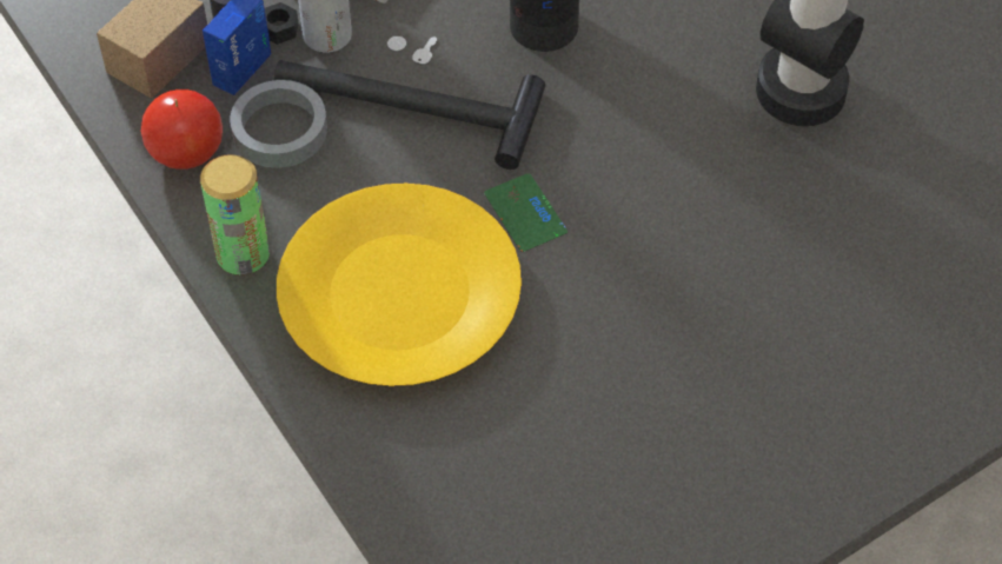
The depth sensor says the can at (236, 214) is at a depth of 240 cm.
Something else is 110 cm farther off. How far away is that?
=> 350 cm
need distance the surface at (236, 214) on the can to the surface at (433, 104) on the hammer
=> 36 cm
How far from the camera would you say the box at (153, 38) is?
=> 264 cm
